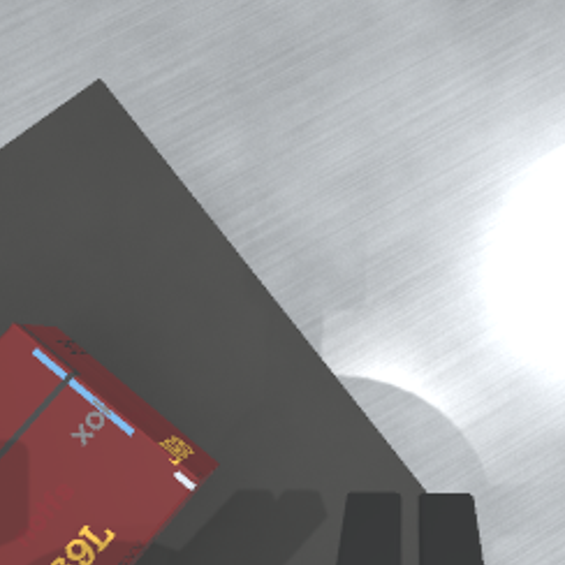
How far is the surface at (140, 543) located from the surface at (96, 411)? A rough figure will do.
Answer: 4 cm
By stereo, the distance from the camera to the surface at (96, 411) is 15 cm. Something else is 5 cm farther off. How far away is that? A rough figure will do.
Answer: 20 cm
